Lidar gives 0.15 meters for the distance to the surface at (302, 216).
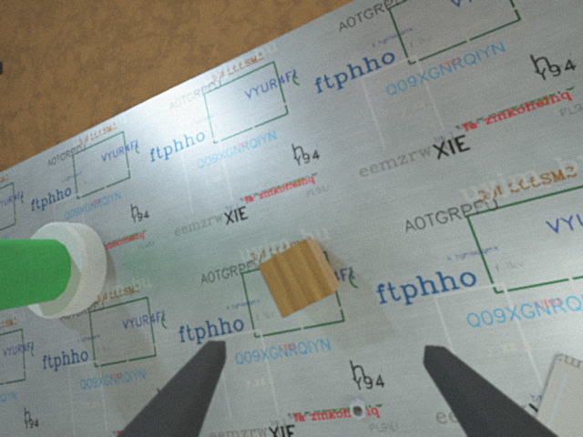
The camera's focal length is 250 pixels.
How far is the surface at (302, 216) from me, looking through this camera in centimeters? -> It's 15 centimeters, as stated.
